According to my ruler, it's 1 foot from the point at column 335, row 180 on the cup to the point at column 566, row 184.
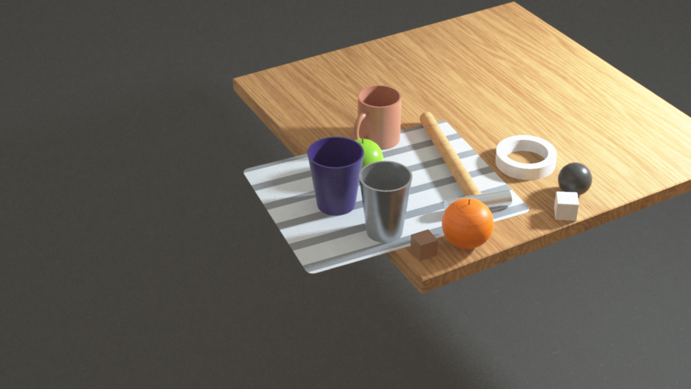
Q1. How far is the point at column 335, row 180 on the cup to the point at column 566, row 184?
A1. 1 foot

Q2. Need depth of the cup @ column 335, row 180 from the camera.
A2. 4.5 feet

